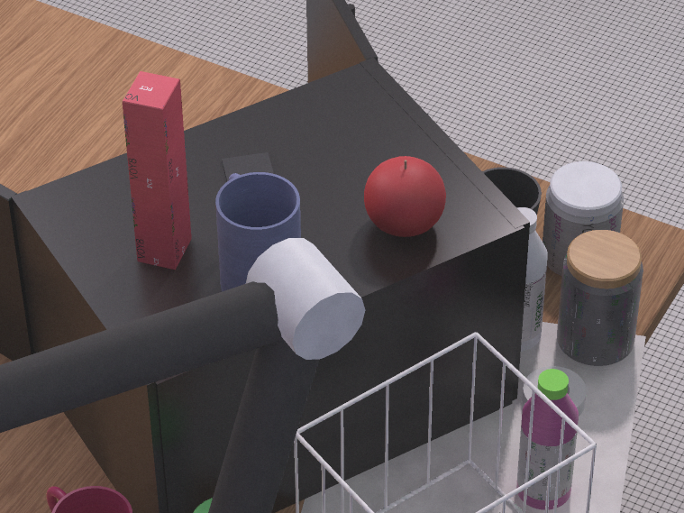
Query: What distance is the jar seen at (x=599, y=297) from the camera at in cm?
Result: 240 centimetres
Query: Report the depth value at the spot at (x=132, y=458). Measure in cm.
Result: 226 centimetres
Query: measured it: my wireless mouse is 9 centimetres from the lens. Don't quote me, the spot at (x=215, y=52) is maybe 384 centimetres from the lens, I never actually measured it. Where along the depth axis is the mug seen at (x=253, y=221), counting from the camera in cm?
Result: 220 centimetres
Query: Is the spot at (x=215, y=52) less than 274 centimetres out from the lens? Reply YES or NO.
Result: NO
